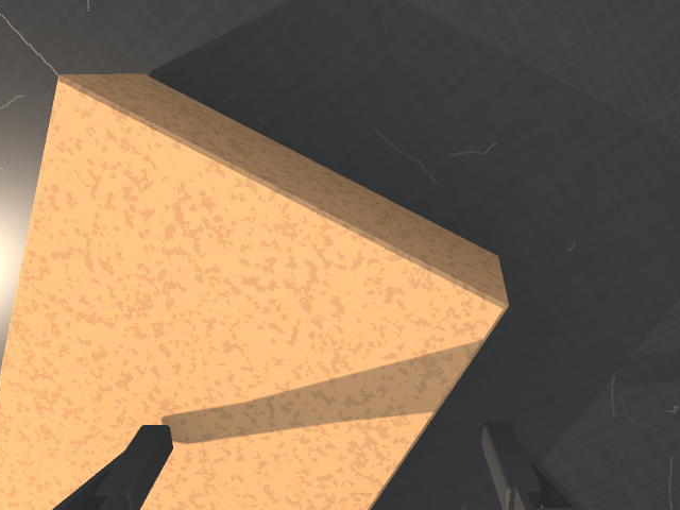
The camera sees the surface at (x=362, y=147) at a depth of 11.4 cm.
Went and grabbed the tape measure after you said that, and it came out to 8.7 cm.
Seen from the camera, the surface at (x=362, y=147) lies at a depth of 8.7 cm.
